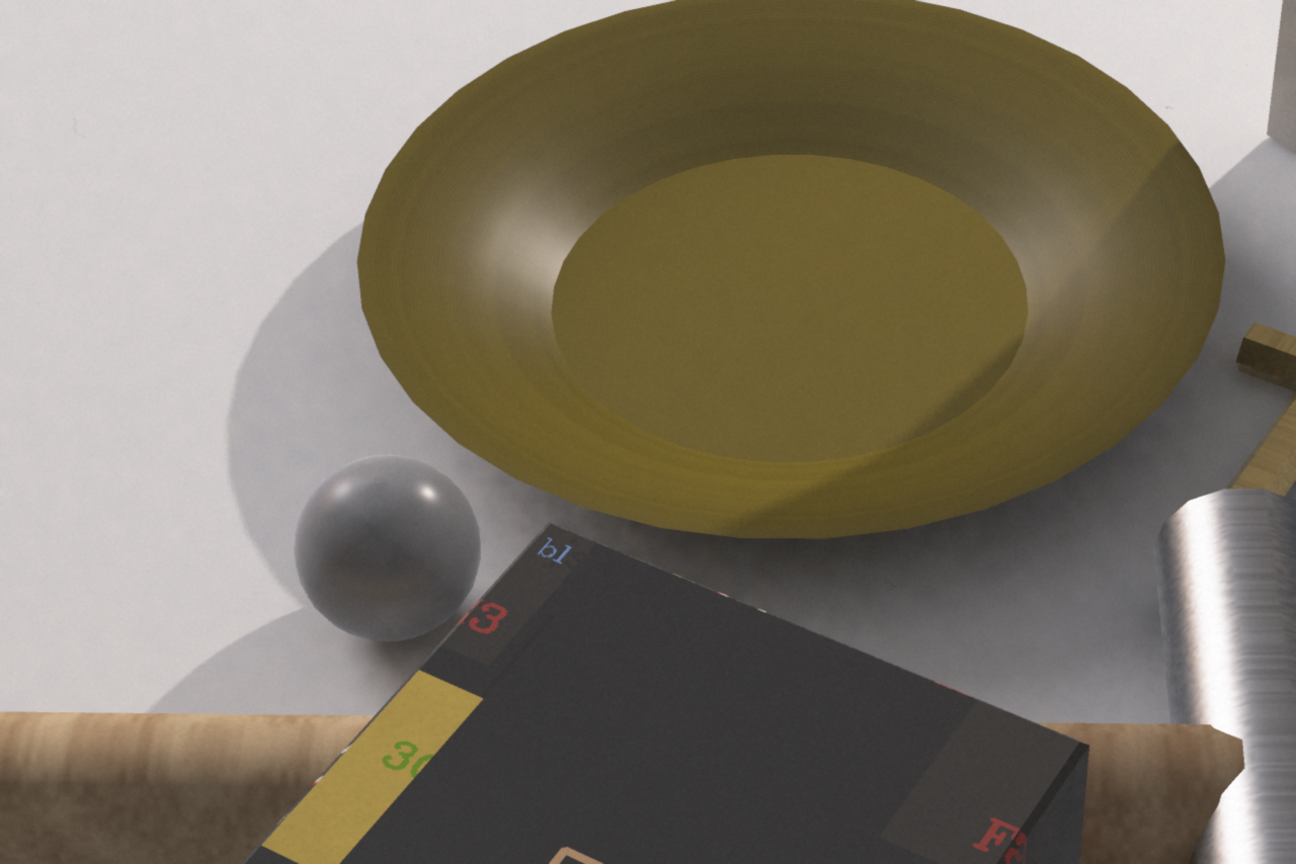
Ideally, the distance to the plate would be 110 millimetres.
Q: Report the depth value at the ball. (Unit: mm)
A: 502 millimetres
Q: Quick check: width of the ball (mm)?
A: 30 millimetres
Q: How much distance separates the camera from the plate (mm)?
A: 584 millimetres
